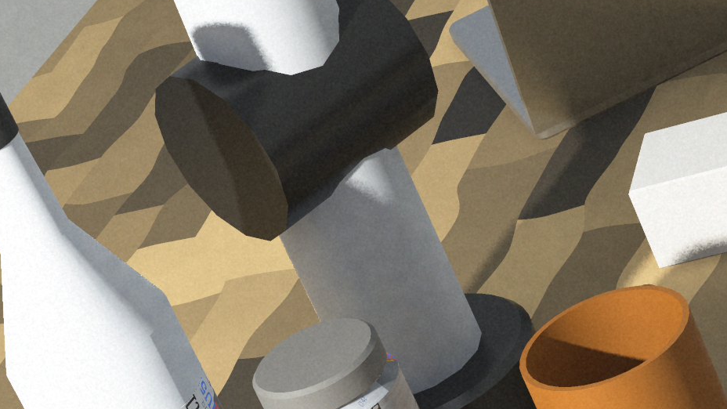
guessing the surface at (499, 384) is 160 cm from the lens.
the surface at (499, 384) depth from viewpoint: 134.3 cm.
